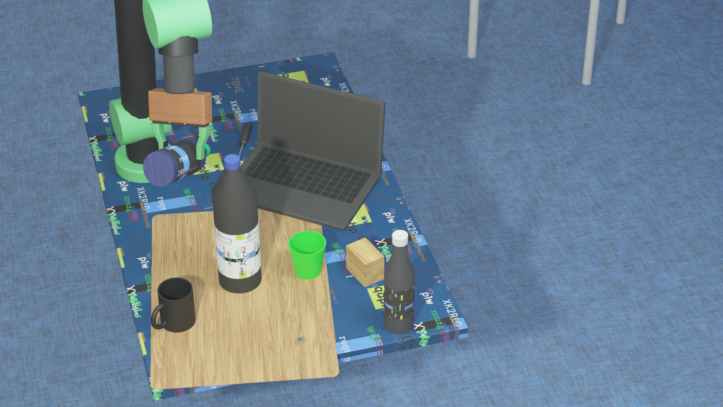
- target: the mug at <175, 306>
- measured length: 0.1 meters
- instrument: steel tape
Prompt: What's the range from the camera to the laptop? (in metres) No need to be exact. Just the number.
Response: 3.3

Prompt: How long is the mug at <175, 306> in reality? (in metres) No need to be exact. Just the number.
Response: 0.1

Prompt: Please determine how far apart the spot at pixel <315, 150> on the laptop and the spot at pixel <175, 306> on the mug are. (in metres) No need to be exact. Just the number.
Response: 0.6

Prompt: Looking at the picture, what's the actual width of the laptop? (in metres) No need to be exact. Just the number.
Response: 0.3

